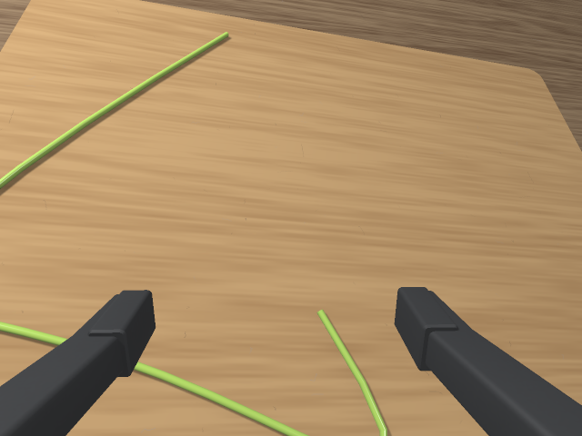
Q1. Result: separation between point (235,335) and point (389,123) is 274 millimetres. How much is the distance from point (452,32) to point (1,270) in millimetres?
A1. Roughly 586 millimetres

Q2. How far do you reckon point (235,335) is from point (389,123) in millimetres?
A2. 274 millimetres

